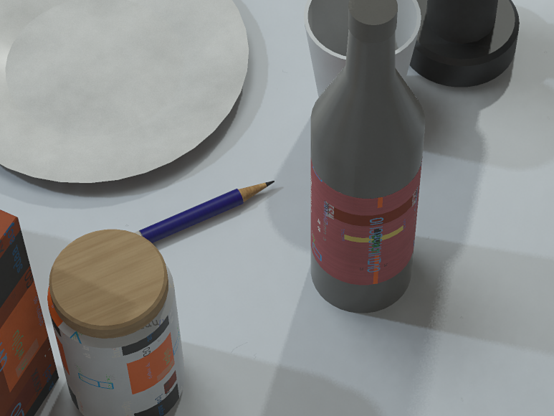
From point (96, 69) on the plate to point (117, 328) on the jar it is 35.2 centimetres.
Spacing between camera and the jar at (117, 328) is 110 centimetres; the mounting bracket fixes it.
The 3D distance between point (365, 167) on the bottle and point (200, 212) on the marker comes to 22.8 centimetres.
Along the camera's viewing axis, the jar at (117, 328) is 110 centimetres out.
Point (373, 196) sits 114 centimetres from the camera.
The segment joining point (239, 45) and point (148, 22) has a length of 8.5 centimetres.
